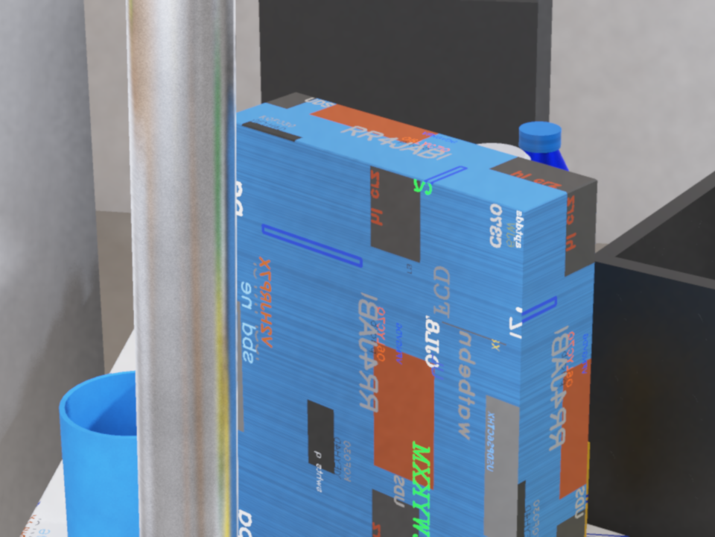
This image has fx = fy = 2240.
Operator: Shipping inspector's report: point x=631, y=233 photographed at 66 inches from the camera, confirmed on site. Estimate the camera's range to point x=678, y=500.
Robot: About 65.2 inches
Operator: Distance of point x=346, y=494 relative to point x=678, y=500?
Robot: About 11.7 inches
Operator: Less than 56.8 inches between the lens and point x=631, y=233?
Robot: No
